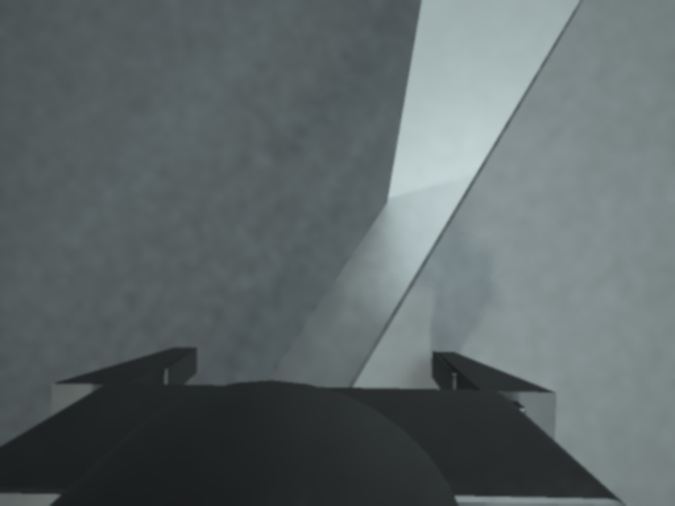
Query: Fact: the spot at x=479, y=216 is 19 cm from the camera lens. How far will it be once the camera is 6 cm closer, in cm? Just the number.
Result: 13
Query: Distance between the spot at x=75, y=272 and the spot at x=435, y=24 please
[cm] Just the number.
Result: 155.5
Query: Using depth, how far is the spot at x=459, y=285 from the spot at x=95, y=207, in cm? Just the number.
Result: 23.3
